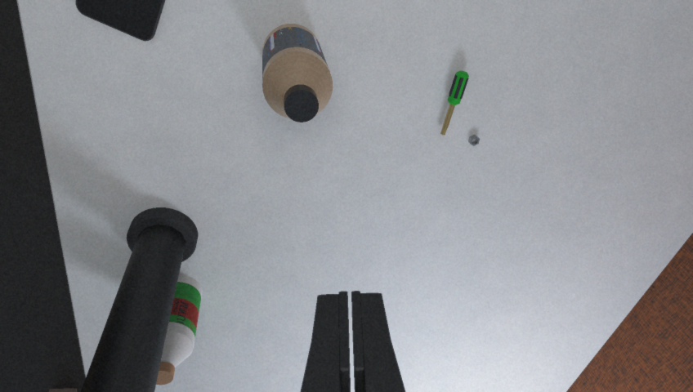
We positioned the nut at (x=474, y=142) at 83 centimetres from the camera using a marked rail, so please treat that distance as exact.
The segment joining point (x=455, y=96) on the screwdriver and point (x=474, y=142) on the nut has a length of 12 centimetres.
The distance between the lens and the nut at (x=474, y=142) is 83 centimetres.
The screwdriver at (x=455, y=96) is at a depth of 75 centimetres.
